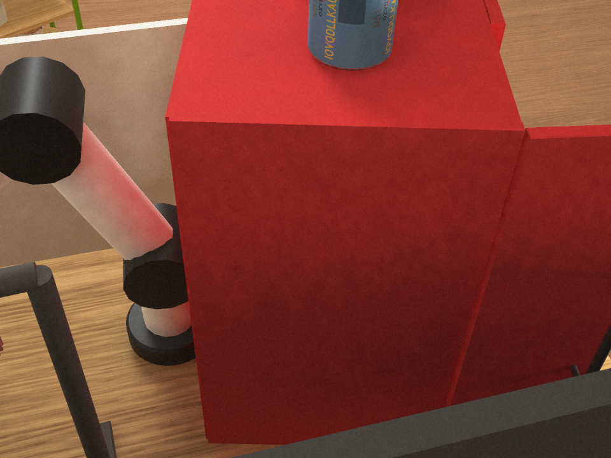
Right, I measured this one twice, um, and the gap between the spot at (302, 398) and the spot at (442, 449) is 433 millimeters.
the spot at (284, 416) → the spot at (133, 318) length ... 234 millimeters.
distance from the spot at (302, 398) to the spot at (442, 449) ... 433 millimeters.
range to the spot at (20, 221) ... 1344 millimeters.
